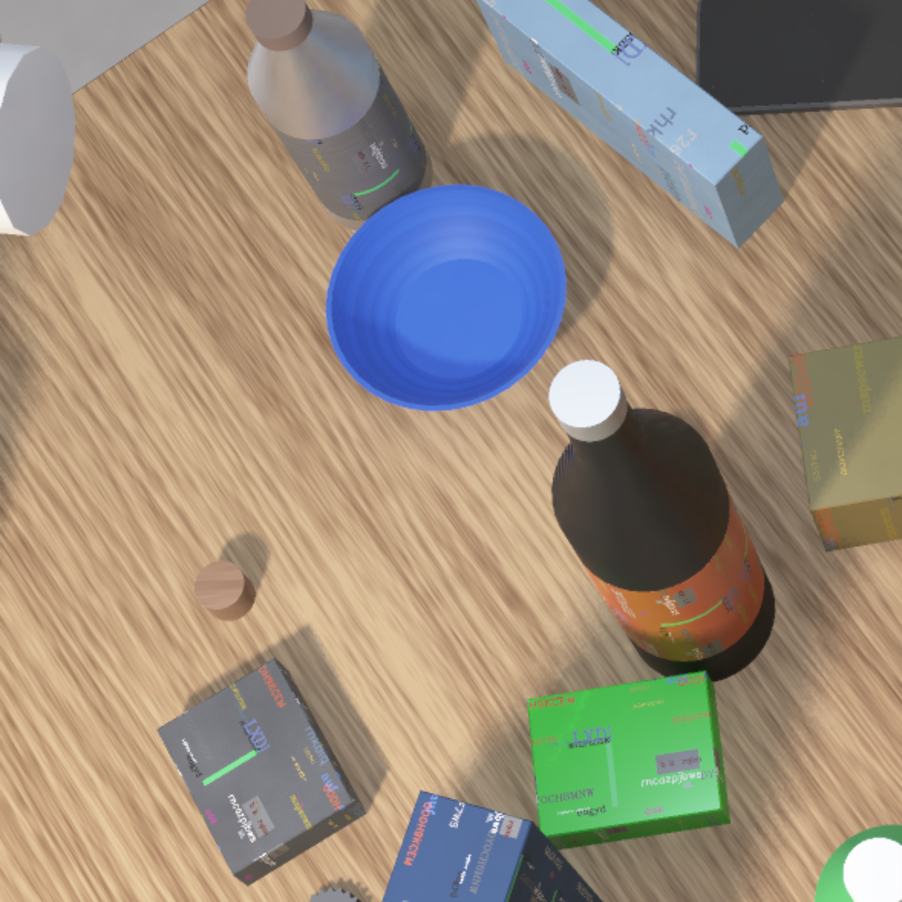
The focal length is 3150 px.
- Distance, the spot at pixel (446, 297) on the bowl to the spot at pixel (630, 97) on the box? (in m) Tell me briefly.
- ~0.15 m
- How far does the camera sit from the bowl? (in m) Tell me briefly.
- Depth: 1.67 m.
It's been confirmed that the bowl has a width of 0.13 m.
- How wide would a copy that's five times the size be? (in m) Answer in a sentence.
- Going by the figure you gave, it's 0.65 m.
